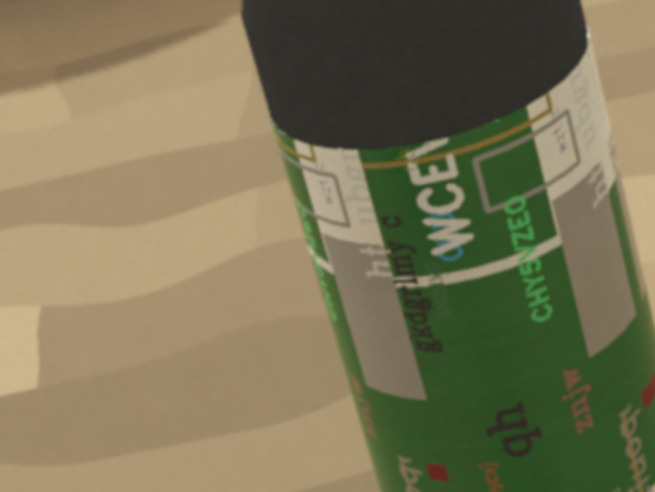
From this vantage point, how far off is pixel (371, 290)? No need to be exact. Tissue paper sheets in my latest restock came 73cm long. 36cm
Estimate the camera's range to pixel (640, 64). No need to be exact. 56cm
